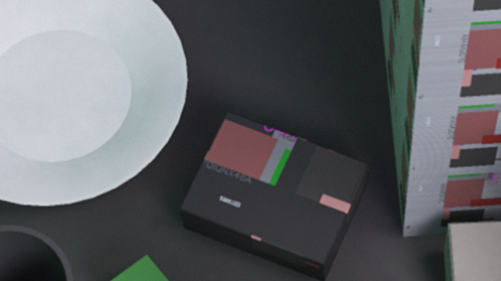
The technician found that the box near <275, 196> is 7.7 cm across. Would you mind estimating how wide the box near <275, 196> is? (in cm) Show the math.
Real size ≈ 7.7 cm (from the question)
So the width is 7.7 cm.
